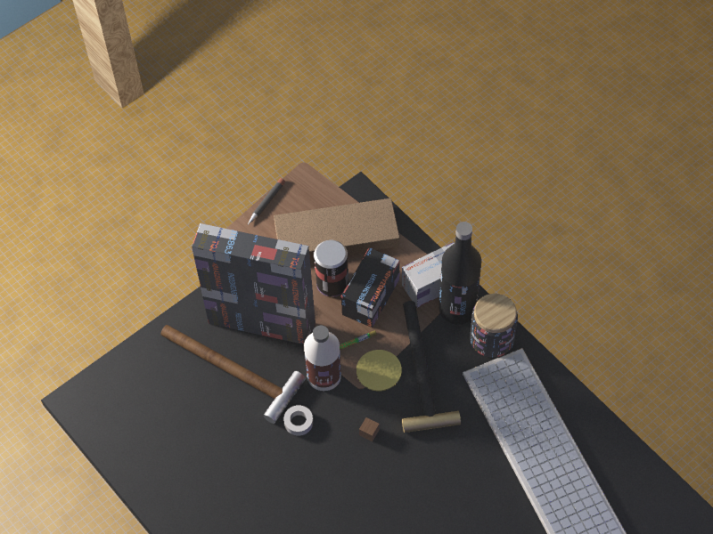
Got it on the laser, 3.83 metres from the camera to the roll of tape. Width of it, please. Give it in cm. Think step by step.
Distance = 383.0 cm (your figure)
Endpoints: (284, 420), (312, 420)
Size in pixels = 312 - 284 = 28 px
Focal length ≈ 1470 px
Physical size = distance * size in pixels / focal length = 383.0 * 28 / 1470 = 7.3 cm
